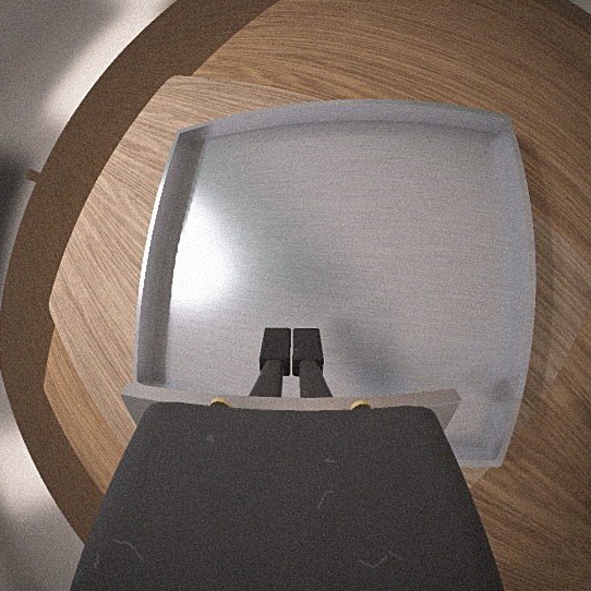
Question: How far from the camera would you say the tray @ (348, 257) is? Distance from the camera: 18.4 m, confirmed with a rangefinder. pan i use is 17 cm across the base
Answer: 18.4 m can't be right. It looks like about 18.4 cm.

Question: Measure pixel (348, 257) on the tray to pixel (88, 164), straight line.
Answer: 269.3 cm.

